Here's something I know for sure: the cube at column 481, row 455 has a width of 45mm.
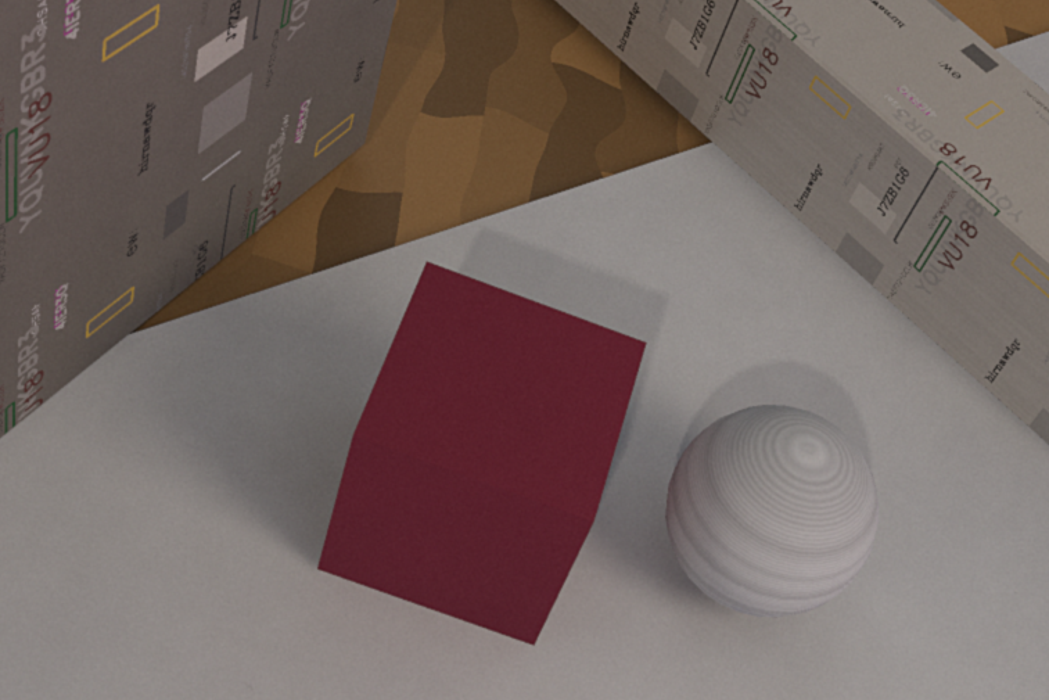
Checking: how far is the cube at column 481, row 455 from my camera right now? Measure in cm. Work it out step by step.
Actual size ≈ 4.5 cm (from the question)
Edge pixels: (364, 412), (601, 498)
Size in the image = √((601 − 364)² + (498 − 412)²) = 252 px
Focal length ≈ 1750 px
Distance from the camera = focal length × actual size / size in the image = 1750 × 4.5 / 252 = 31.2 cm
